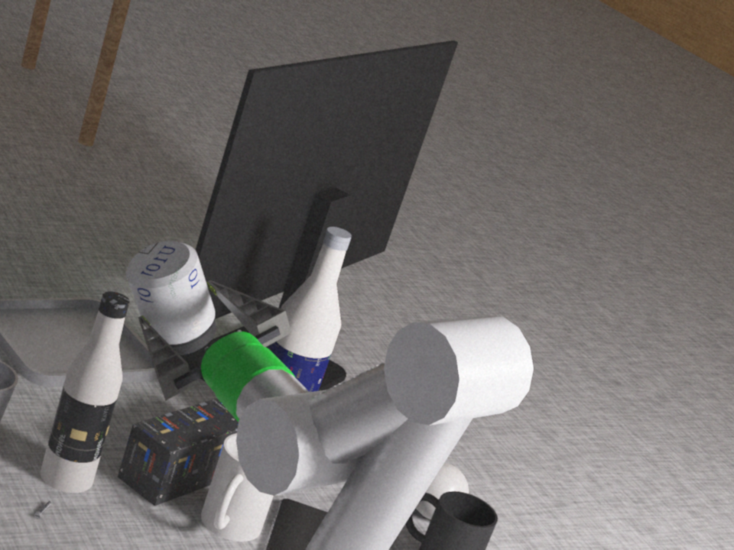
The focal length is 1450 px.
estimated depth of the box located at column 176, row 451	1605 millimeters
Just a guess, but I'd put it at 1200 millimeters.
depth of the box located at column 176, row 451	1605 millimeters
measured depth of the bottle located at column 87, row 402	1552 millimeters
